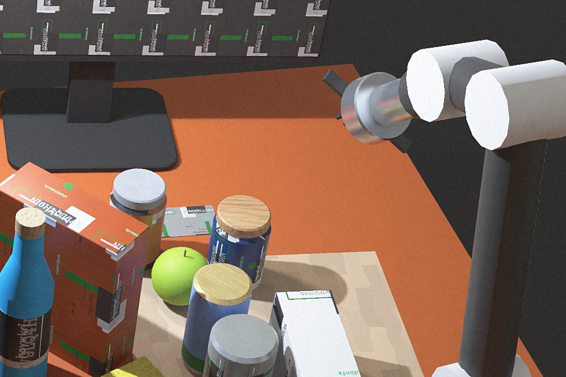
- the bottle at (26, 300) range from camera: 1.63 m
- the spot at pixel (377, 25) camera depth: 3.71 m
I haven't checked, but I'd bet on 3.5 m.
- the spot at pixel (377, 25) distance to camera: 3.71 m
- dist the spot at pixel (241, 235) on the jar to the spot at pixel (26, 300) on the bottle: 0.3 m
